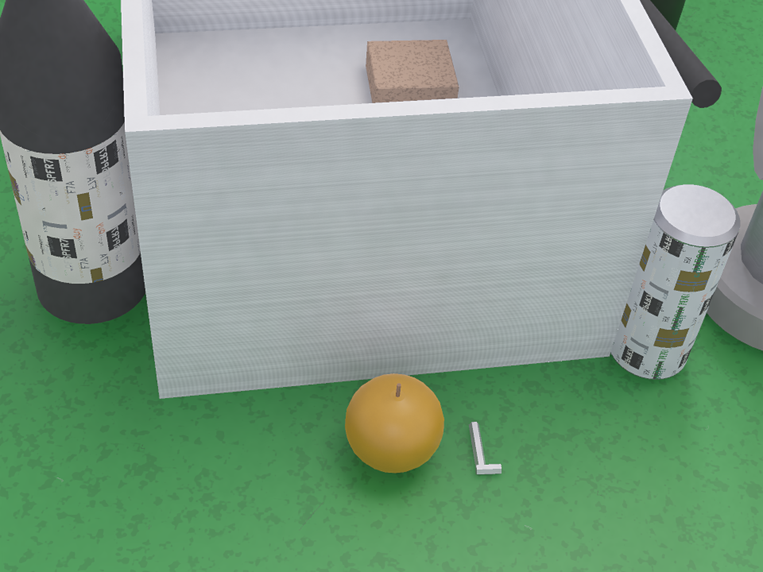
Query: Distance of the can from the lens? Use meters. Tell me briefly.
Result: 0.707 m or so.
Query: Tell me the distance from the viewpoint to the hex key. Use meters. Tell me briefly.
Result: Maybe 0.725 m.
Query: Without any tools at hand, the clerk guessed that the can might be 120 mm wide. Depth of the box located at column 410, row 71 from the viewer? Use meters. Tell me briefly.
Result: That's 0.944 m.
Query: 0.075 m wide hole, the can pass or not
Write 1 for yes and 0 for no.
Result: 1
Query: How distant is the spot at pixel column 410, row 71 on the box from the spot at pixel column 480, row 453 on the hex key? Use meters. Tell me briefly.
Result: ~0.355 m
